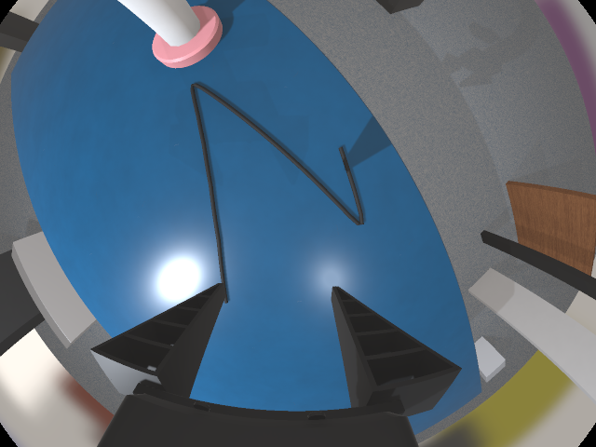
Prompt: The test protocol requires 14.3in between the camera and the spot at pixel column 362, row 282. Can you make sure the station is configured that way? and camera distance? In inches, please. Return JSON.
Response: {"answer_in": 10.2}

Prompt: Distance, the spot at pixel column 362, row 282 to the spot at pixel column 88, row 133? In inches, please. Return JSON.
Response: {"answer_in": 17.3}

